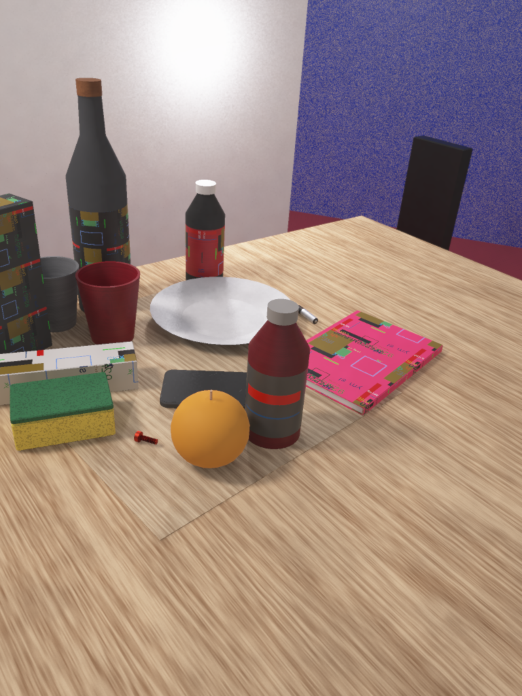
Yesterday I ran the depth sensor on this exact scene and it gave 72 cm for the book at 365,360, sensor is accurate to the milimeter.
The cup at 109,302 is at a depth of 68.8 cm.
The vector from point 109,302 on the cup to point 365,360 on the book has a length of 30.7 cm.
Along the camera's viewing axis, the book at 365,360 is 72 cm out.
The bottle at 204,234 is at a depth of 84.8 cm.
